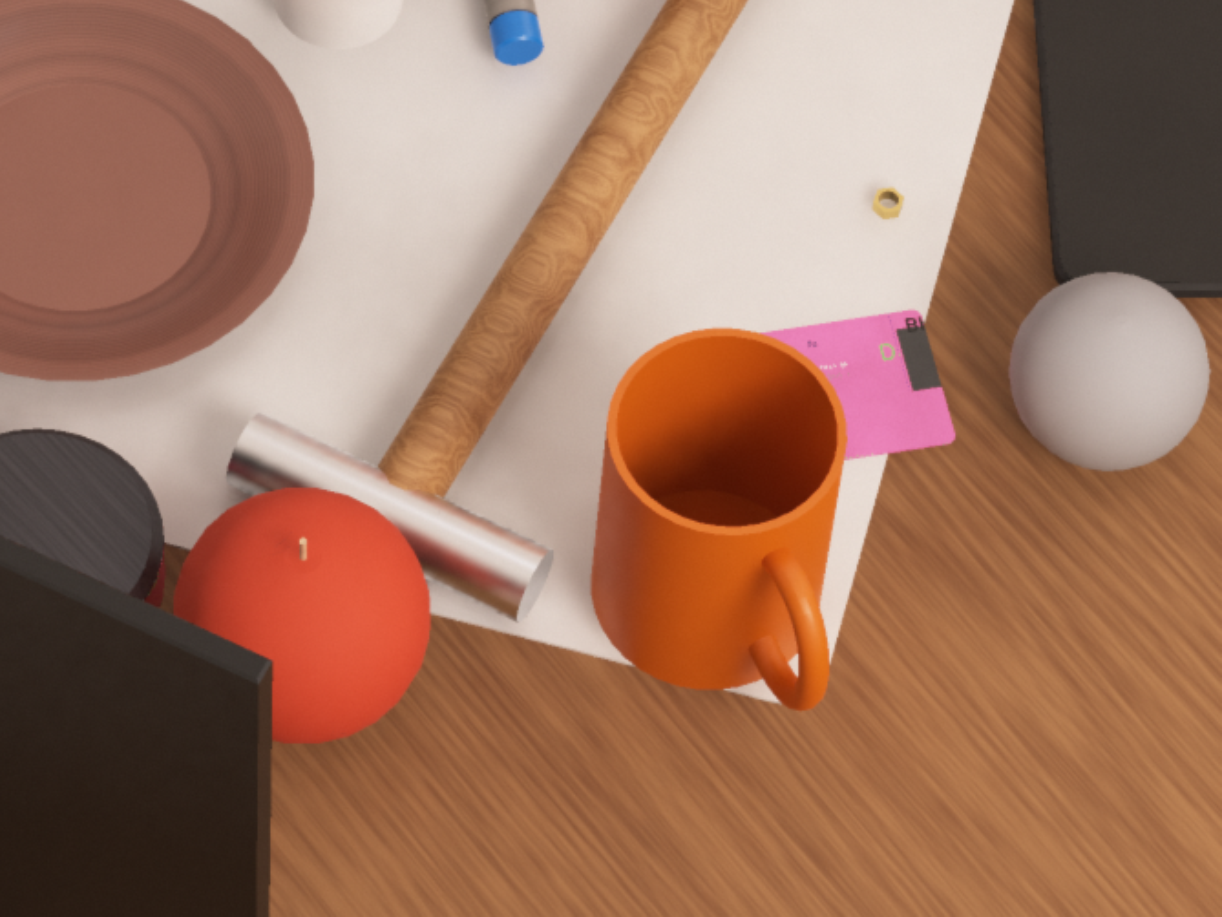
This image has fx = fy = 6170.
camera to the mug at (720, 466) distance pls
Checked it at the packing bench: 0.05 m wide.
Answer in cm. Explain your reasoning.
Actual size ≈ 5.0 cm (as stated)
Opposite edges: (600, 506), (831, 524)
Apparent size = √((831 − 600)² + (524 − 506)²) = 232 px
Depth = focal length × actual size / apparent size = 6170 × 5.0 / 232 = 133.0 cm
